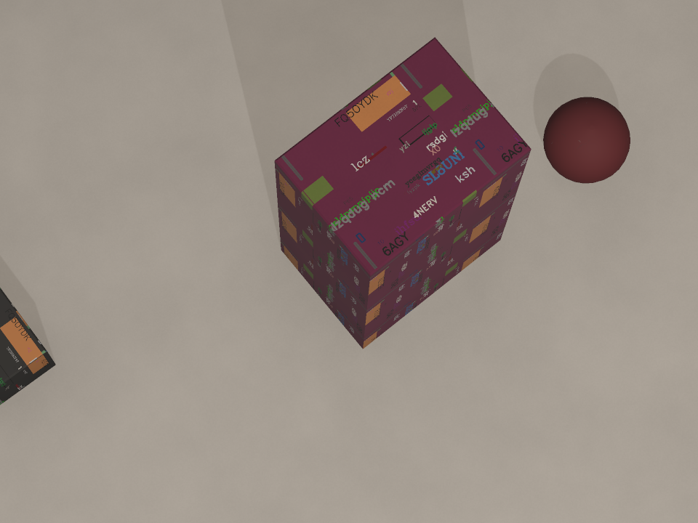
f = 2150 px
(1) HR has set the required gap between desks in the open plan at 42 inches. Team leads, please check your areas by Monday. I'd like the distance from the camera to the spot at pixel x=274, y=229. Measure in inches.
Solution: roughly 42.2 inches
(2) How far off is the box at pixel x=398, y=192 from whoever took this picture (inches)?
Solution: roughly 35.8 inches
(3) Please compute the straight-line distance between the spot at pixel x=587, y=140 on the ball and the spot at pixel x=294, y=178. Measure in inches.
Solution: roughly 7.6 inches
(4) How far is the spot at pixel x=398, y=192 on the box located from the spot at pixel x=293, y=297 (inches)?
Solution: roughly 6.6 inches
